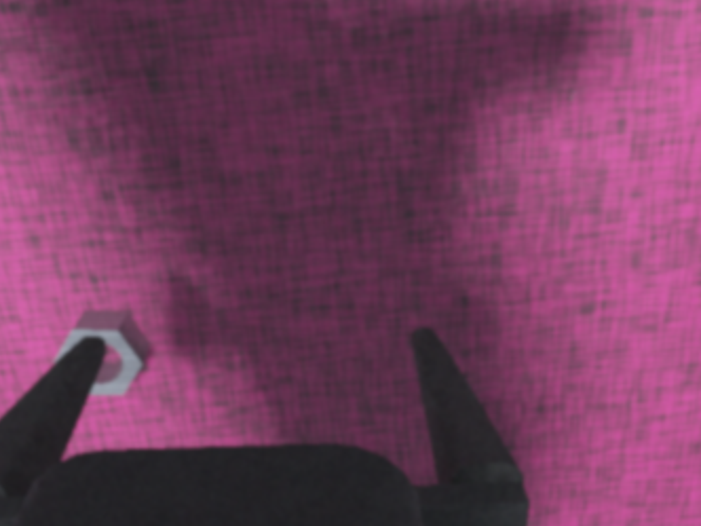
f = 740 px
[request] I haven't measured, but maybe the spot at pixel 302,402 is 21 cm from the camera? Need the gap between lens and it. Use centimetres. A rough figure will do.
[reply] 28 cm.
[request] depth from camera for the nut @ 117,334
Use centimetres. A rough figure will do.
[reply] 25 cm.
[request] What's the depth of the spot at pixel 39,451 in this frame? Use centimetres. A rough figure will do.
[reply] 14 cm.
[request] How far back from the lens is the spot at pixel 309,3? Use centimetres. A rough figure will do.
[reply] 22 cm.
